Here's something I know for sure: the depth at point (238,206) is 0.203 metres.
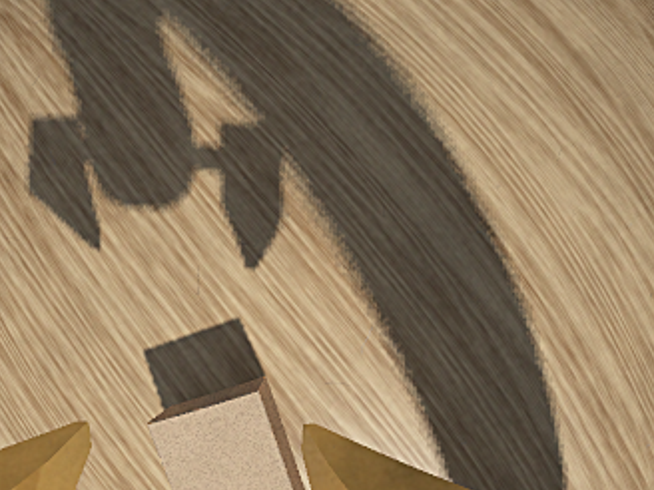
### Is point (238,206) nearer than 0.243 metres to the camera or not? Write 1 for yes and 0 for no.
1

